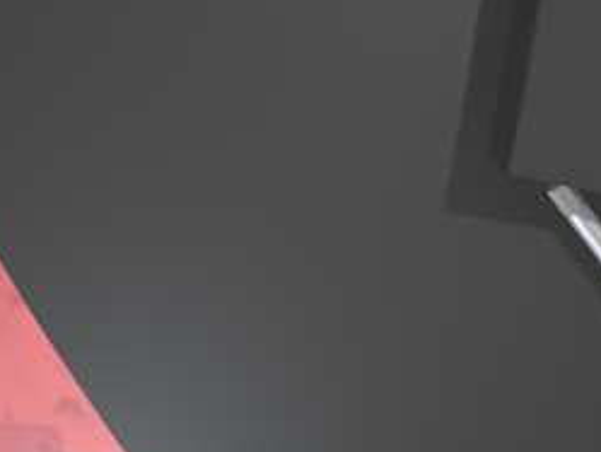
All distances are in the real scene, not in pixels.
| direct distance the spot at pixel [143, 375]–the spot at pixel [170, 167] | 7 cm. |
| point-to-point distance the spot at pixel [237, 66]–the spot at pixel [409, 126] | 5 cm. |
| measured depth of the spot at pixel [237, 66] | 20 cm. |
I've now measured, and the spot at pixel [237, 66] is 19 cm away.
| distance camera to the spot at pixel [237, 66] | 19 cm. |
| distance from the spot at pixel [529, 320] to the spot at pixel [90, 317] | 14 cm. |
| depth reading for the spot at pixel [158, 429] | 22 cm. |
